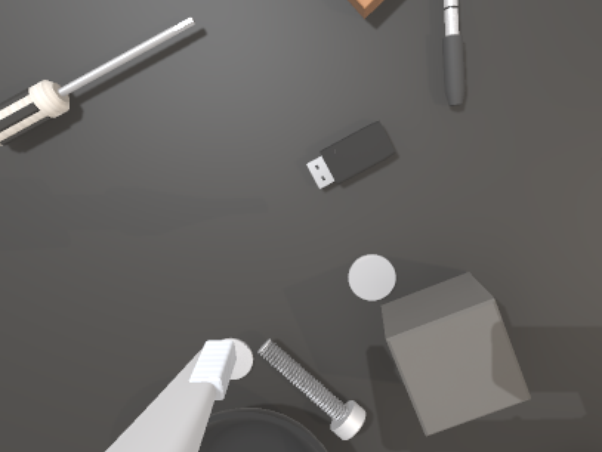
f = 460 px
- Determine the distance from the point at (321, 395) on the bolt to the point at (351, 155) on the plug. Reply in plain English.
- Around 12.5 cm.
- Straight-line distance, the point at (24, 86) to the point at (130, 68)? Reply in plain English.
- That's roughly 5.5 cm.
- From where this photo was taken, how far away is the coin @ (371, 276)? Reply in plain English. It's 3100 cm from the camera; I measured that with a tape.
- I think there's been a mix-up: it looks like 24 cm, not 3100 cm.
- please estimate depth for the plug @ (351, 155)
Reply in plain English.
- Its depth is about 22.7 cm.
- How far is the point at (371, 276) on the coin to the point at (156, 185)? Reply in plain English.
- It's about 12.2 cm.
